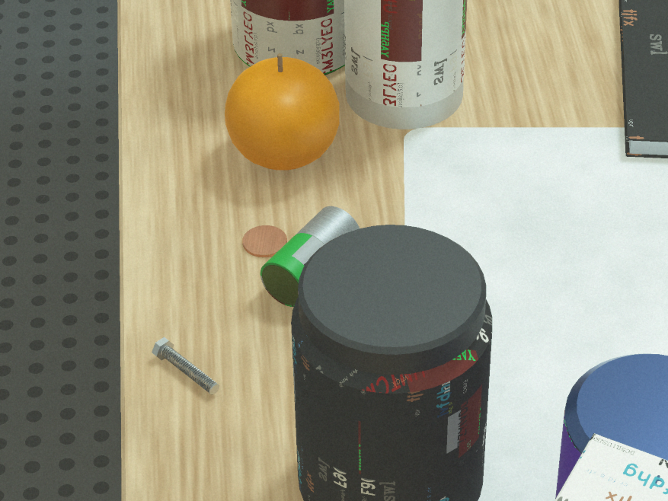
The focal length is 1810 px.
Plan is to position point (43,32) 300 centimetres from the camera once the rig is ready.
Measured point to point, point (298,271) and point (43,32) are 188 centimetres apart.
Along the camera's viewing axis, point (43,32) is 267 centimetres out.
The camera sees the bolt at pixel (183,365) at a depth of 84 centimetres.
